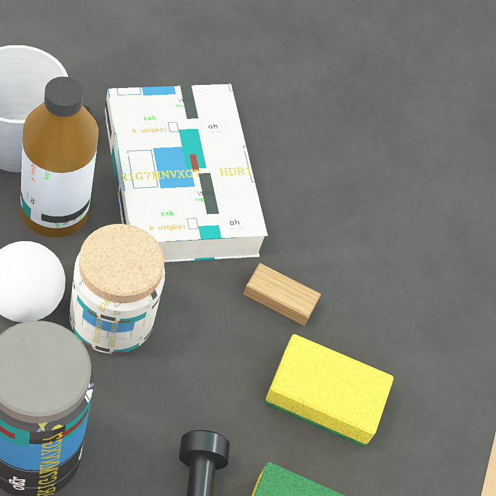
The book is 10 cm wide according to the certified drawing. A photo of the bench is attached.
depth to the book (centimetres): 78.8
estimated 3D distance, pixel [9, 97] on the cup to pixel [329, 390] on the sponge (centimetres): 32.1
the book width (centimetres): 10
